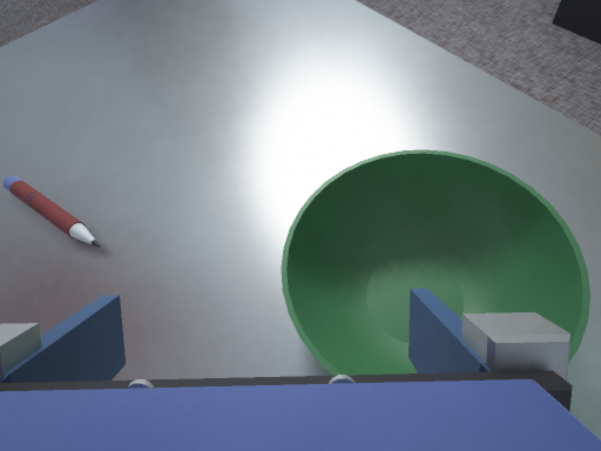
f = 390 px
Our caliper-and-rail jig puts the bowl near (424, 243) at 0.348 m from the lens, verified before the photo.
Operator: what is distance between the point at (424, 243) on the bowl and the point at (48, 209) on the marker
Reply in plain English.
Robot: Straight line: 0.401 m.
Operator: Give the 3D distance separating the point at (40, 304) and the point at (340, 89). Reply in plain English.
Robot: It comes to 0.412 m.
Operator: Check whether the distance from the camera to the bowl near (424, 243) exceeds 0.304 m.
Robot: Yep
